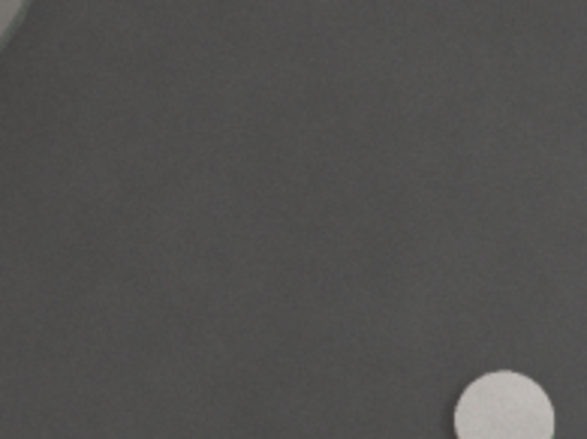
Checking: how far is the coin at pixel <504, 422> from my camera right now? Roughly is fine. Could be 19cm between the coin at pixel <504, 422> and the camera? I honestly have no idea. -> Roughly 23cm from the viewpoint.
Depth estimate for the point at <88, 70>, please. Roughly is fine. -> Estimated at 28cm.
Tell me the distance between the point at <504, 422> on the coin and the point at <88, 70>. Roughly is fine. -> That's roughly 13cm.
